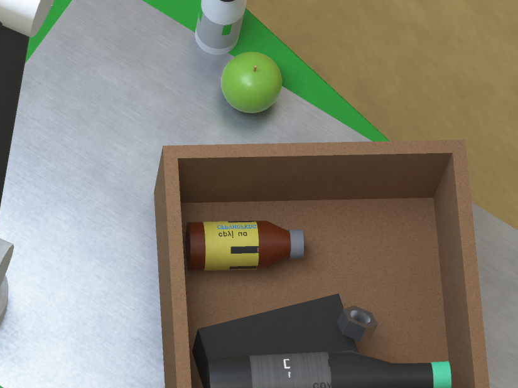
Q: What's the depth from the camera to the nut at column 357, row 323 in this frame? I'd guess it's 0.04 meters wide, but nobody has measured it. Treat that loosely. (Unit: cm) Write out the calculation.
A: Actual size: about 3.6 cm
Edges: (339, 316), (374, 330)
Apparent size = sqrt((374 - 339)^2 + (330 - 316)^2) = 38 px
Focal length: about 2970 px
Depth = focal length * actual size / apparent size = 2970 * 3.6 / 38 = 281.4 cm
